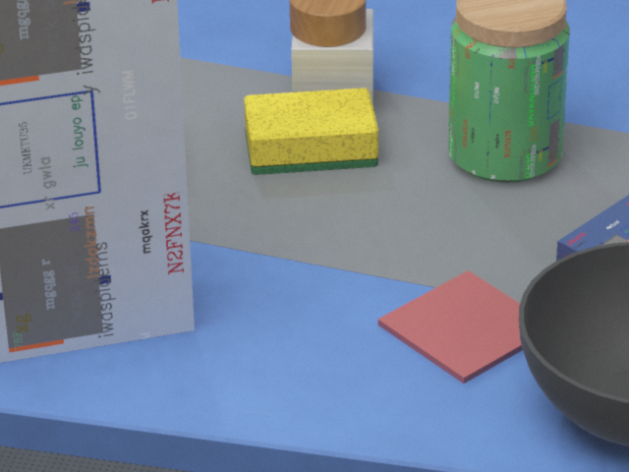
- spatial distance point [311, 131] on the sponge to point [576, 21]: 0.28 m
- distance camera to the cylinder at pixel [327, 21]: 1.54 m
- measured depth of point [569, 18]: 1.69 m
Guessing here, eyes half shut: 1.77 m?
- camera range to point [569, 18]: 1.69 m
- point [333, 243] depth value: 1.46 m
